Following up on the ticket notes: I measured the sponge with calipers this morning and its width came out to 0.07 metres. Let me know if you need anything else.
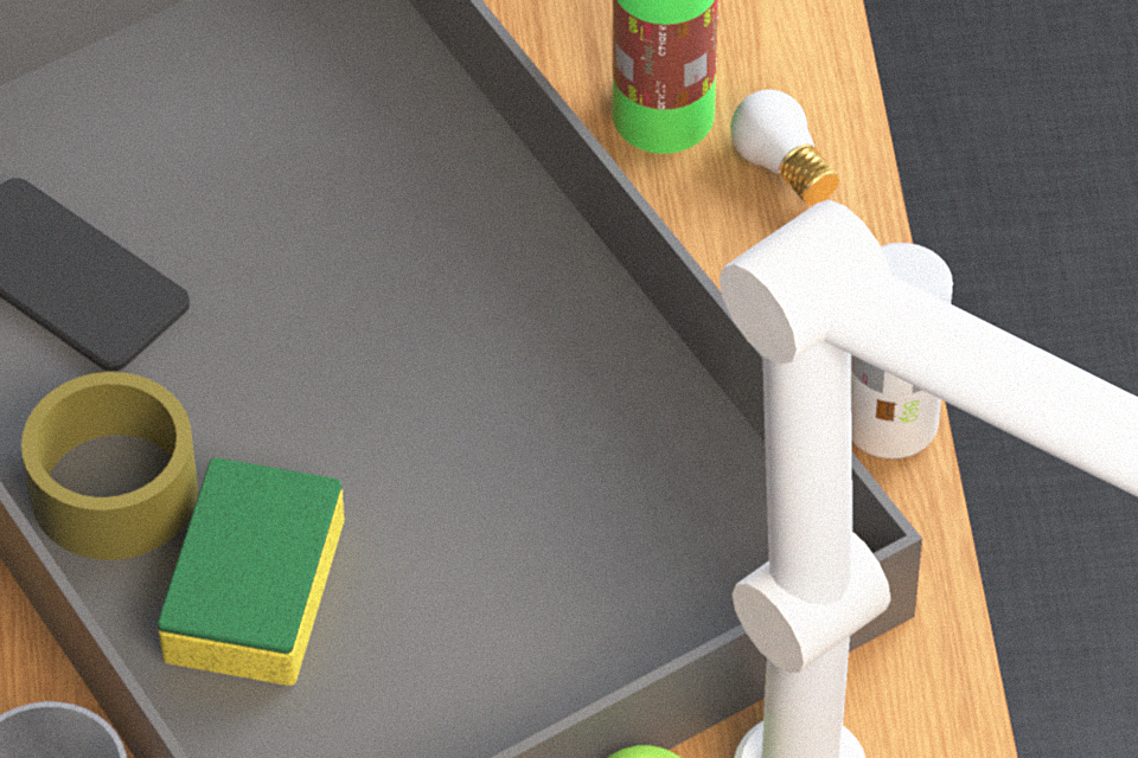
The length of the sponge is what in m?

0.11 metres

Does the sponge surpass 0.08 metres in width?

no

